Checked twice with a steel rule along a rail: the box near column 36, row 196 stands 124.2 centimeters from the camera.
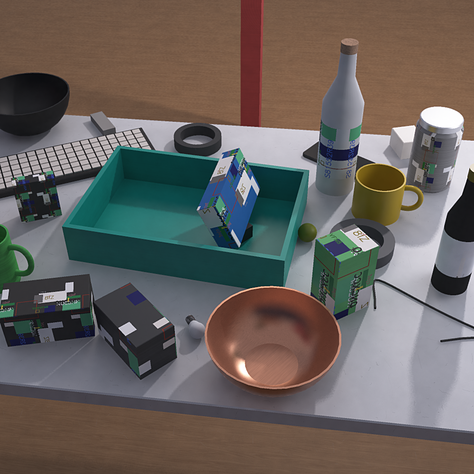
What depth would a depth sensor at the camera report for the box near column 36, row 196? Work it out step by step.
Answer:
Depth ≈ 124.2 cm (given)
There's nothing to calculate: the depth is 124.2 cm.
